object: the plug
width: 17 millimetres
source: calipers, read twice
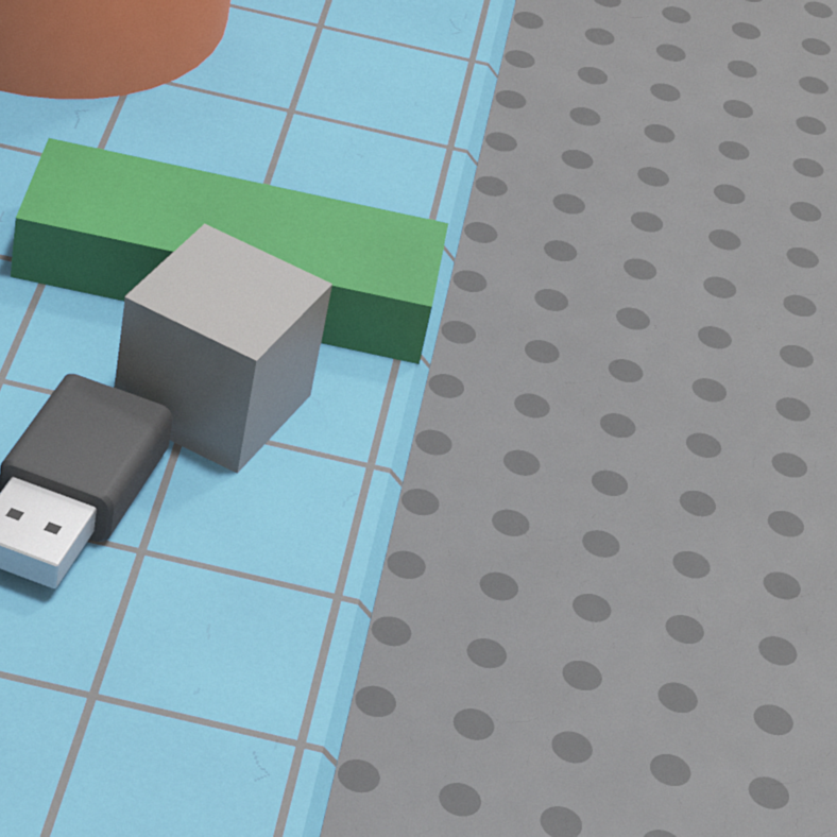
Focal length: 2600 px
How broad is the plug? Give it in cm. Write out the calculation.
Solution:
Actual size ≈ 1.7 cm (your figure)
Answer: 1.7 cm
